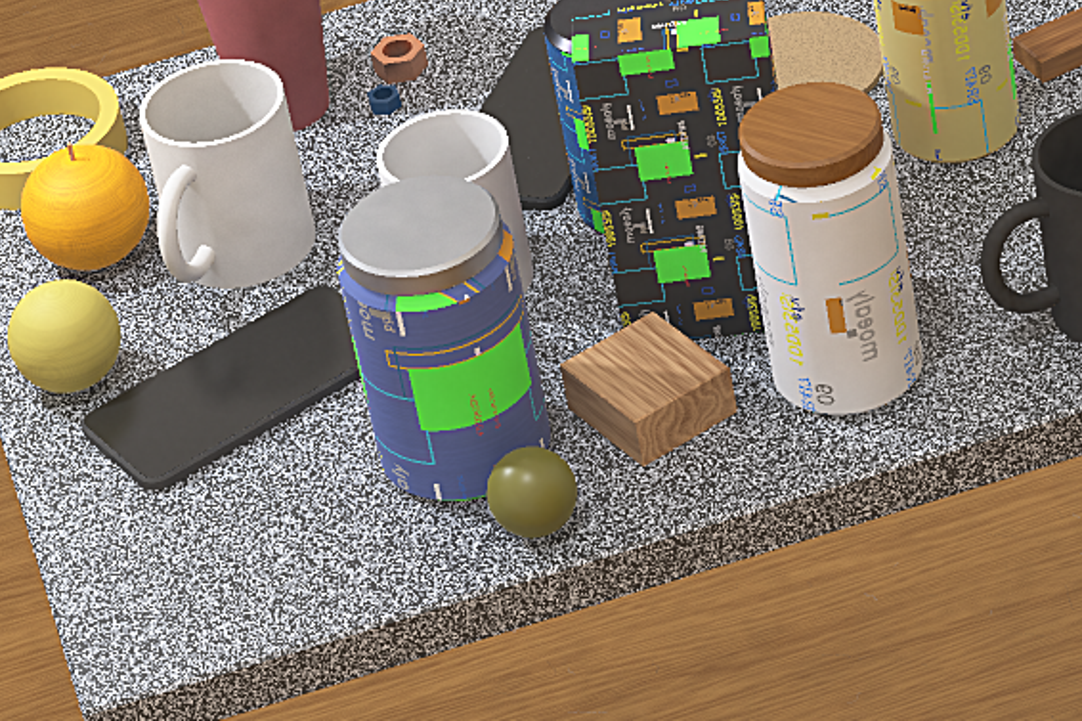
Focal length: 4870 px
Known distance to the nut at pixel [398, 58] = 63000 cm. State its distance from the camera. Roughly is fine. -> 63000 cm can't be right. It looks like about 263 cm.
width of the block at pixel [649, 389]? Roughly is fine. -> I'd put it at 7 cm.
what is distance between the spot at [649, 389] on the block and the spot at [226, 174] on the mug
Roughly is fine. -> It comes to 27 cm.
